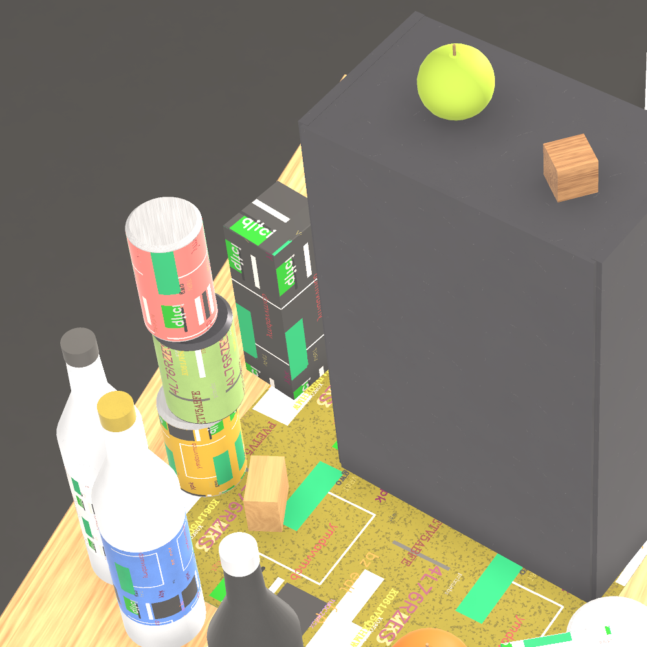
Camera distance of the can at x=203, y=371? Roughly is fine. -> 6 feet, roughly.
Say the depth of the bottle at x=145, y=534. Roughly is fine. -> 6 feet.
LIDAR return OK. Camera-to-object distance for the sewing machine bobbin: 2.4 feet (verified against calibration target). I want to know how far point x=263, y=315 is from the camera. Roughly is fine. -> The camera is 7 feet from point x=263, y=315.
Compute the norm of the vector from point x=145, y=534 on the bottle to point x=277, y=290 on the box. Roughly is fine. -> Around 1 foot.
